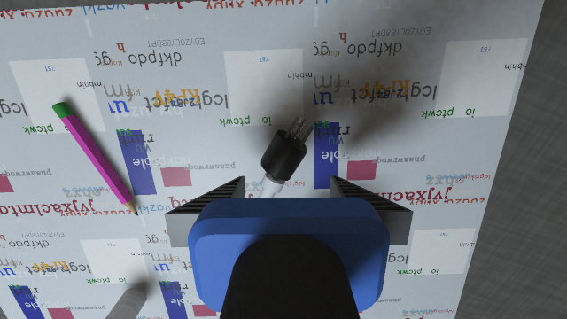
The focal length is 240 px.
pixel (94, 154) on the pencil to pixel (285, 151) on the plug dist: 15.9 centimeters
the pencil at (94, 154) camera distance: 19.7 centimeters
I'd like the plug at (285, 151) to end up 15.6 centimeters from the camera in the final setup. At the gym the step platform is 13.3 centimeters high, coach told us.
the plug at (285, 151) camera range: 16.6 centimeters
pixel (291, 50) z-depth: 17.8 centimeters
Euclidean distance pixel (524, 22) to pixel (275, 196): 22.6 centimeters
